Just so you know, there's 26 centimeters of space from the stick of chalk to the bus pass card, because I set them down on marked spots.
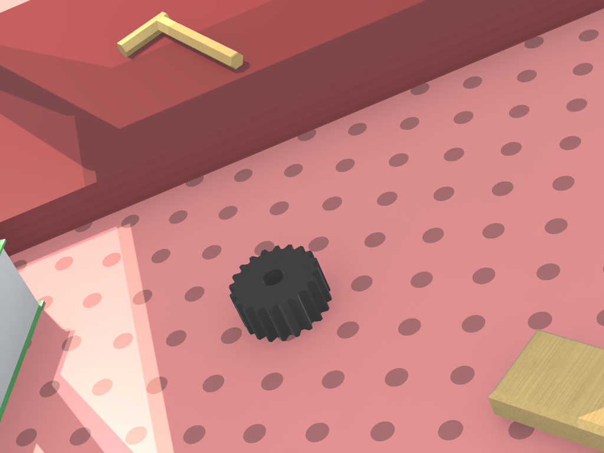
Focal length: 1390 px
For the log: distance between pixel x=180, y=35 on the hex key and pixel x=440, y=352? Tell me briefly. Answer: The Euclidean distance from pixel x=180, y=35 on the hex key to pixel x=440, y=352 measures 23.3 centimeters.
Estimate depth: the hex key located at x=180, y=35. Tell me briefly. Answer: The distance from the camera to the hex key located at x=180, y=35 is 62.5 centimeters.
